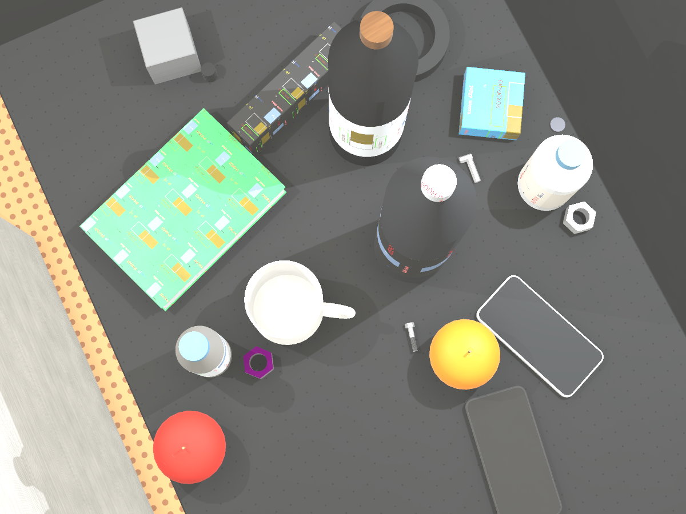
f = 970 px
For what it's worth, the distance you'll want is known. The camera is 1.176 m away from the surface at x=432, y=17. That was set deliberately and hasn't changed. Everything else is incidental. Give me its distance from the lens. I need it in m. 1.176 m
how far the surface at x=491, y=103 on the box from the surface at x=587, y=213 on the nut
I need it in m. about 0.172 m
